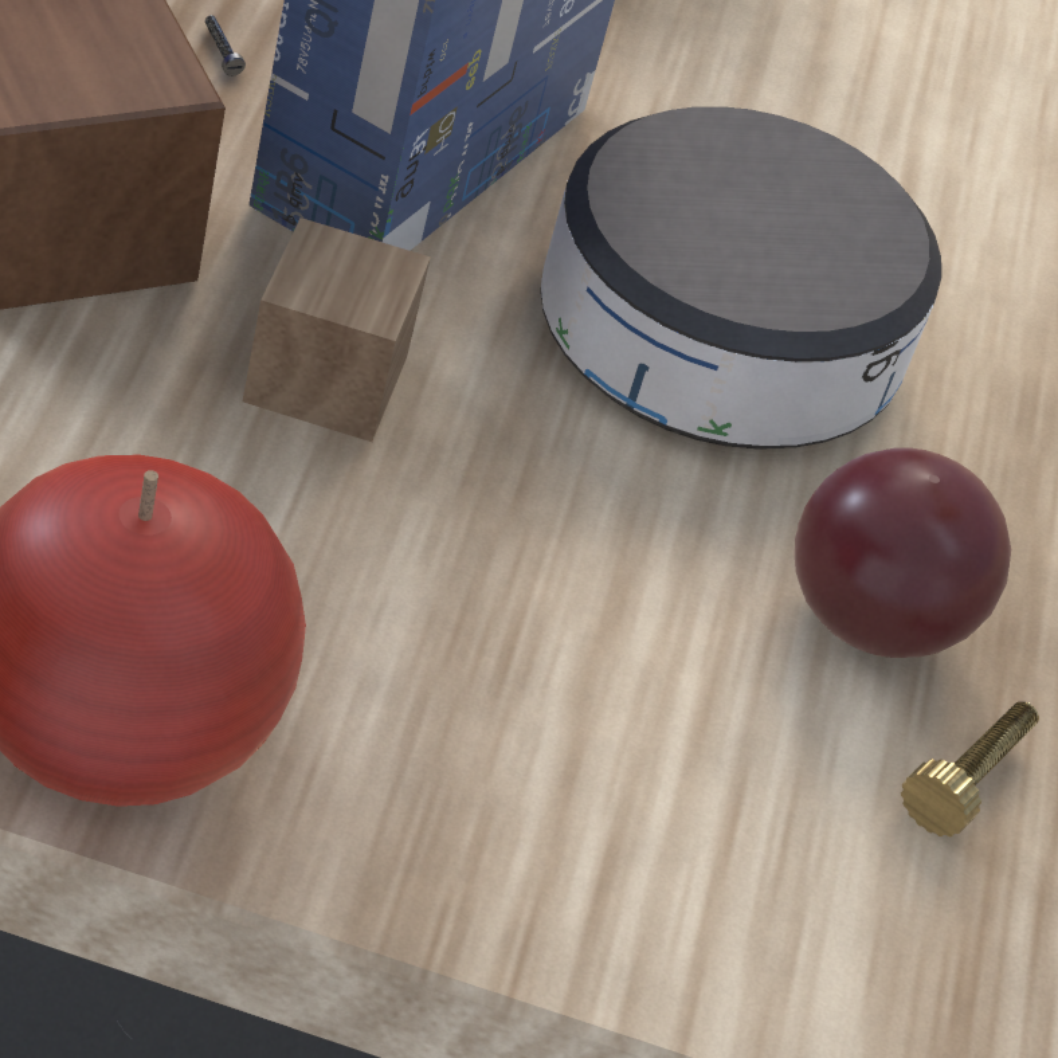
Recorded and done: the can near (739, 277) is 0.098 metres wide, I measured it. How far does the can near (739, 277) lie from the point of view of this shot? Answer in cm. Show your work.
Actual size = 9.8 cm, as given
Opposite edges: (558, 217), (918, 337)
Size in pixels = √((918 − 558)² + (337 − 217)²) = 379 px
Focal length ≈ 2790 px
Depth = focal length × actual size / size in pixels = 2790 × 9.8 / 379 = 72.1 cm
